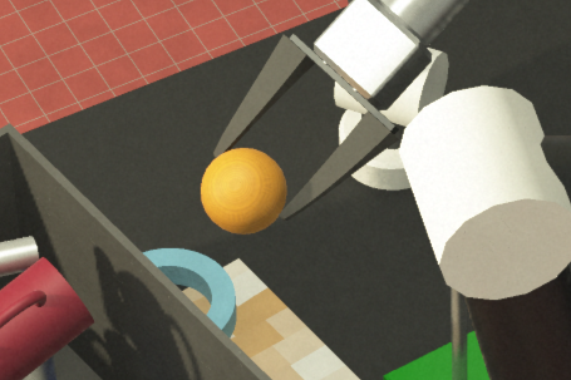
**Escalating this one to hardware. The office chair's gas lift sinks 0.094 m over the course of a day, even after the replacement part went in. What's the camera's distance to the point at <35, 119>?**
~5.07 m.

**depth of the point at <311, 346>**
~3.85 m.

